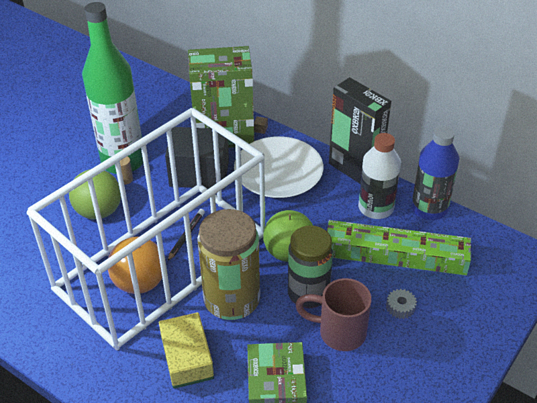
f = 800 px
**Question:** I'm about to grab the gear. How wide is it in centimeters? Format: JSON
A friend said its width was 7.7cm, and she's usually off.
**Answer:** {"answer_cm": 4.1}

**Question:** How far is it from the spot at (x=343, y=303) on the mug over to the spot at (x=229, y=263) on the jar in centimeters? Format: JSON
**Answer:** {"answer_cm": 18.7}

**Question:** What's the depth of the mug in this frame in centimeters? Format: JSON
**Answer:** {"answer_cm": 114}

